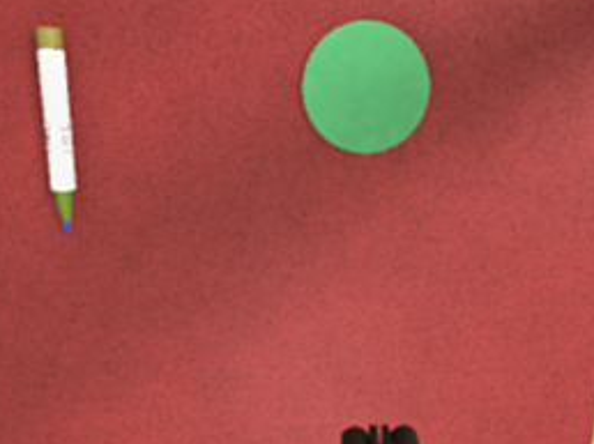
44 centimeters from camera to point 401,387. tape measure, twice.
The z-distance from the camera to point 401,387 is 44 centimeters.
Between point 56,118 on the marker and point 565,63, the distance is 33.4 centimeters.
